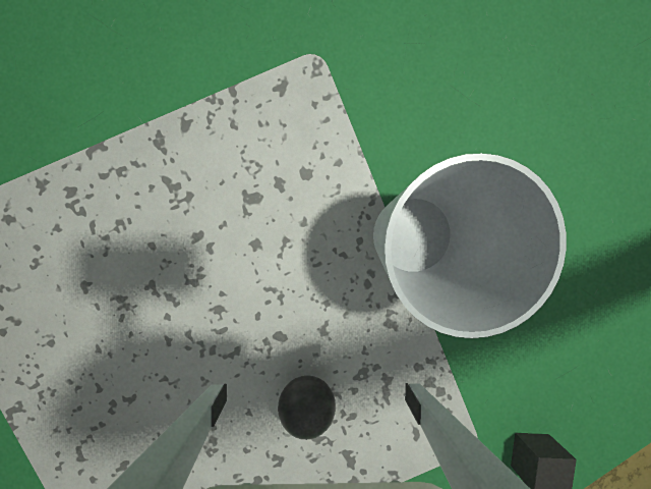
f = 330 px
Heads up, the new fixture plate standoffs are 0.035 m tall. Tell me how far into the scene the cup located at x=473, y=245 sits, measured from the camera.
0.23 m.
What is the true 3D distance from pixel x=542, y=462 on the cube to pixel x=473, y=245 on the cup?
0.177 m.
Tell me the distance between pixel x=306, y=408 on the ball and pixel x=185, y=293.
0.124 m.
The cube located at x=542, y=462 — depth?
0.253 m.
